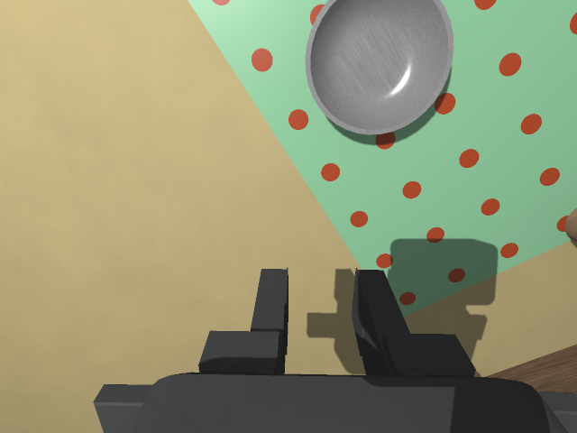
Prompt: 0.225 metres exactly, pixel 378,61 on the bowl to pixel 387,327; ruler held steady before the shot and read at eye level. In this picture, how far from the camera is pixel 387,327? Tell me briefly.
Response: Depth: 0.131 metres.

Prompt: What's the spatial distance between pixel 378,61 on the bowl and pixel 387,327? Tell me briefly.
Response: Straight line: 0.225 metres.

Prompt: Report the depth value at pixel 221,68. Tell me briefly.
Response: Depth: 0.286 metres.

